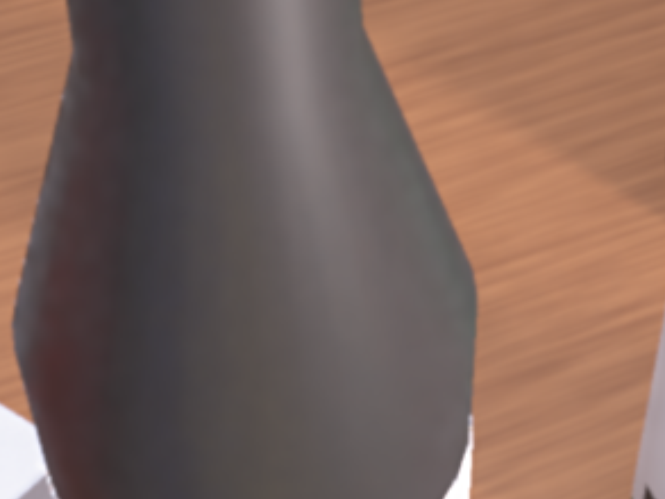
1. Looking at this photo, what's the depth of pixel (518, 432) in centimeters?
35
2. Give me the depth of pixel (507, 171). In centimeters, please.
42
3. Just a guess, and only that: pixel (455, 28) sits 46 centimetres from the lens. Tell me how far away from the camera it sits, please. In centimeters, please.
48
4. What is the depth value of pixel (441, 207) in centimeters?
18
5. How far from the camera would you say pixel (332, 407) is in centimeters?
16
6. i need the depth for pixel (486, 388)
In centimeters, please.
36
